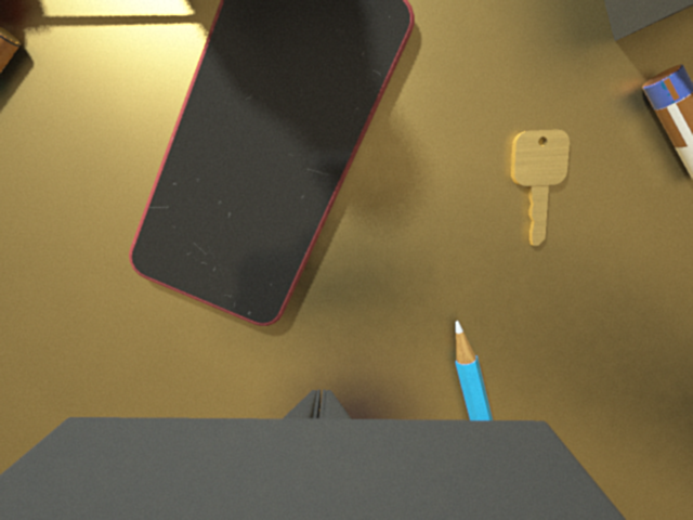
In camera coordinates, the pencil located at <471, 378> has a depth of 187 millimeters.
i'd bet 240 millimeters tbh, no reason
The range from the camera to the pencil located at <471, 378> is 187 millimeters.
